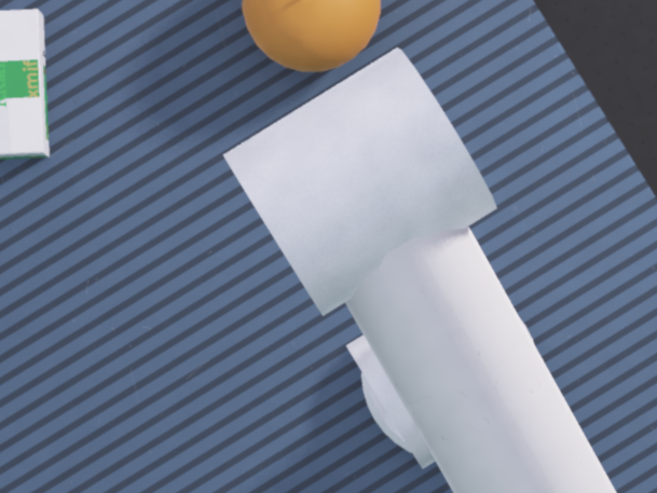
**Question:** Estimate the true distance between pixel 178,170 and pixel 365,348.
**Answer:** Estimated: 0.8 feet.

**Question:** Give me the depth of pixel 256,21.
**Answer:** It's roughly 6.2 feet from the lens.

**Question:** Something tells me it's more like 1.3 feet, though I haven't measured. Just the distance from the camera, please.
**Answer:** It's roughly 6.2 feet from the lens.

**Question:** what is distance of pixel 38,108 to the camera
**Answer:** Somewhere near 6.3 feet.

